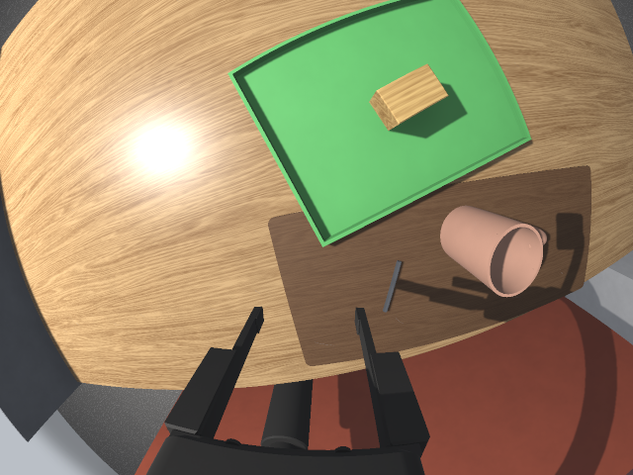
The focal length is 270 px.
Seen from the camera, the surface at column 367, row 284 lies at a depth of 12.8 in.
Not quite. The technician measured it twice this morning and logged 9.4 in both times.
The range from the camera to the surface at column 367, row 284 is 9.4 in.
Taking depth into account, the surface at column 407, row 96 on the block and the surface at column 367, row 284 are 6.3 in apart.
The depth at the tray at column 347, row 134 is 8.1 in.
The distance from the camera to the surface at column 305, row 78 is 7.7 in.
